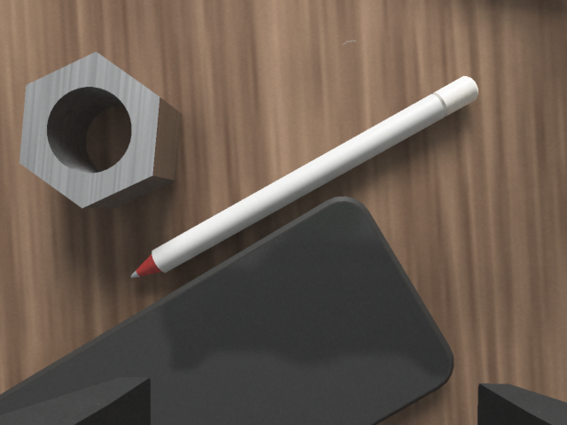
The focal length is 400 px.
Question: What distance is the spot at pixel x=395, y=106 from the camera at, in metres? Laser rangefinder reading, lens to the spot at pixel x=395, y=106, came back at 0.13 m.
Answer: The camera depth at the spot at pixel x=395, y=106 is 0.13 m.

